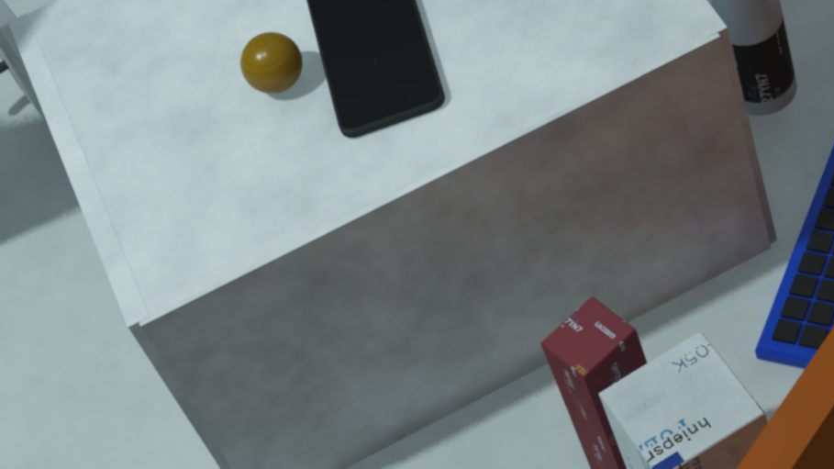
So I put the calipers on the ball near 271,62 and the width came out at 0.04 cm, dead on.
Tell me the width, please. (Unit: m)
0.04 cm can't be right. It looks like about 0.04 meters.
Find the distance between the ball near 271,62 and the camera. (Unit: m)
1.36 meters.
